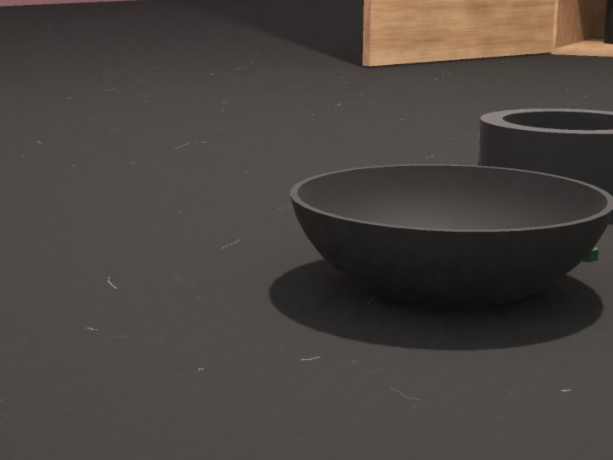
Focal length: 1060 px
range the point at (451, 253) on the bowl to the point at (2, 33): 75.3 inches
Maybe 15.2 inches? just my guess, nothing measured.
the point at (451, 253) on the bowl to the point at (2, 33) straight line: 75.3 inches
